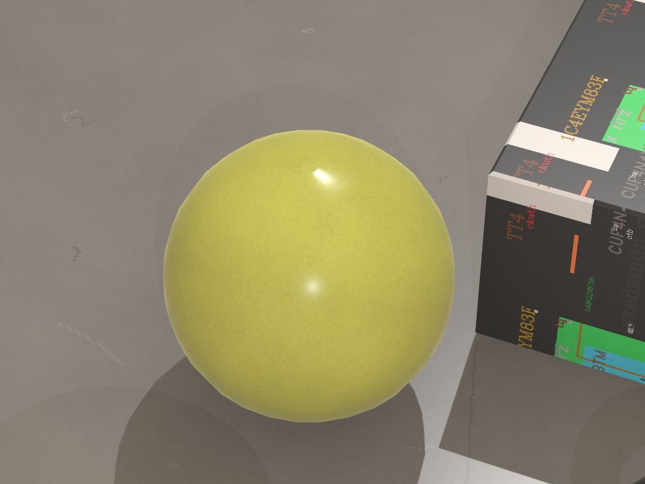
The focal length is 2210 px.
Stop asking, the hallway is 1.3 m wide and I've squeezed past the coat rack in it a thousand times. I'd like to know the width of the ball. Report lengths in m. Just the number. 0.065
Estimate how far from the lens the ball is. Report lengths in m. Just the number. 0.471
